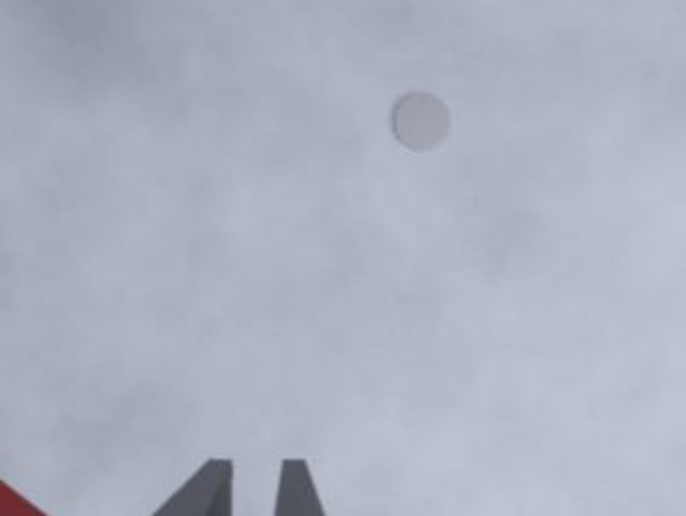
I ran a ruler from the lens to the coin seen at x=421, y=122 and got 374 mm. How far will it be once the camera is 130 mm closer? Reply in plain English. That comes to 244 mm.
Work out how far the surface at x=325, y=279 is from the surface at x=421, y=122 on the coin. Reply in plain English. As the crow flies, the surface at x=421, y=122 on the coin to the surface at x=325, y=279 is 82 mm.
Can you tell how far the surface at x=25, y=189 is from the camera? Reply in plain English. The camera depth at the surface at x=25, y=189 is 368 mm.
